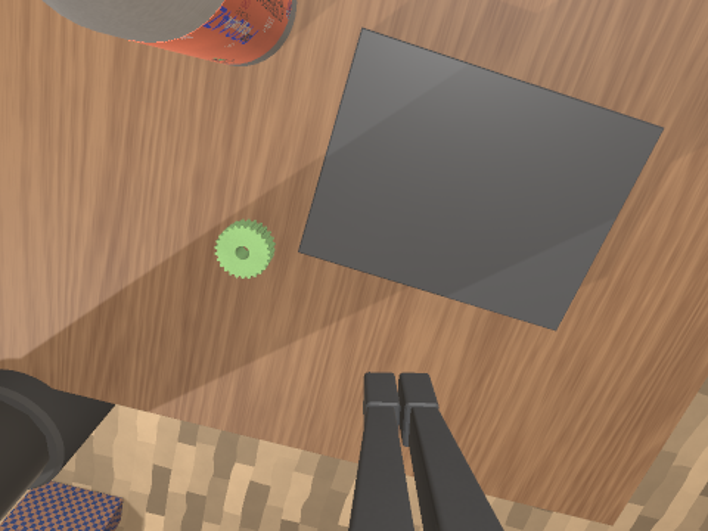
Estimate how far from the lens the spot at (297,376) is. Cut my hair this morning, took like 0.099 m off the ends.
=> 0.3 m
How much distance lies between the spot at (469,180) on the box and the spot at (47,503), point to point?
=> 1.577 m
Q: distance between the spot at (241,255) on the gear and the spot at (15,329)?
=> 0.169 m
